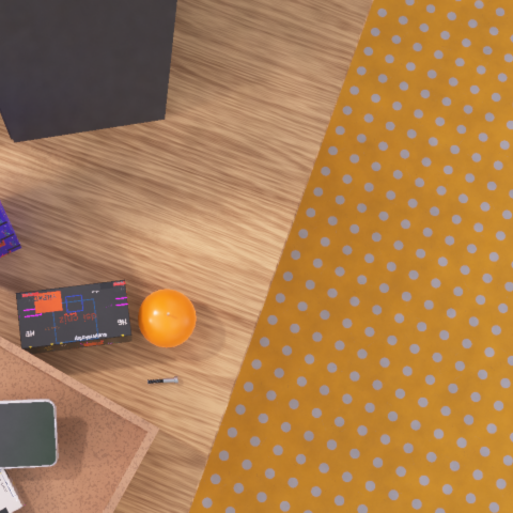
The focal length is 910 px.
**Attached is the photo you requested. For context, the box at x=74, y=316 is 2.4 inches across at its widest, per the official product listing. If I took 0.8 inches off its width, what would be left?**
1.6 inches

